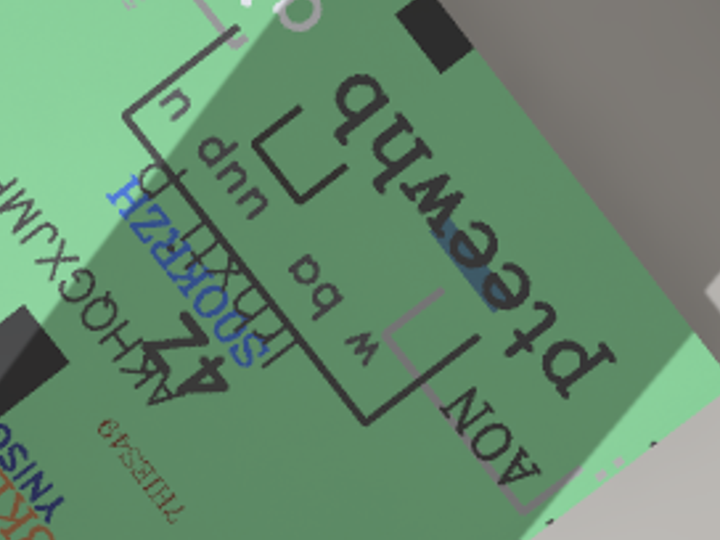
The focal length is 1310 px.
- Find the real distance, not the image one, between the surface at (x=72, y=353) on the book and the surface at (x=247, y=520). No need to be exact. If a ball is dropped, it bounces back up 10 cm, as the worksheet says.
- 4 cm
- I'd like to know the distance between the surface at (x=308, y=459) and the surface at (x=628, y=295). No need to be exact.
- 6 cm
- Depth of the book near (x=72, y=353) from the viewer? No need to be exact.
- 22 cm
